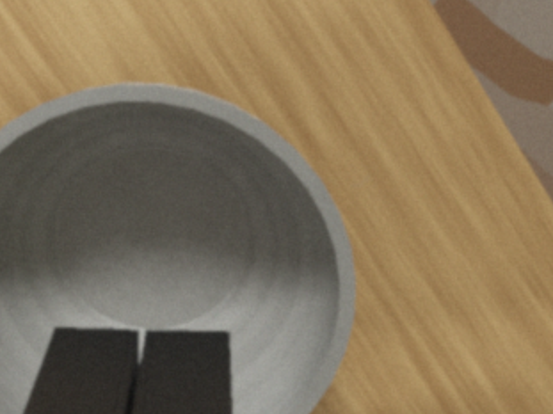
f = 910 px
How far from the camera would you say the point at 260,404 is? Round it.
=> 19 cm.
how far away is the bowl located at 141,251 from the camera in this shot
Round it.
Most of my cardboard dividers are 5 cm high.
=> 20 cm.
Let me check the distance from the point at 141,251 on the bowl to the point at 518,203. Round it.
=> 8 cm.
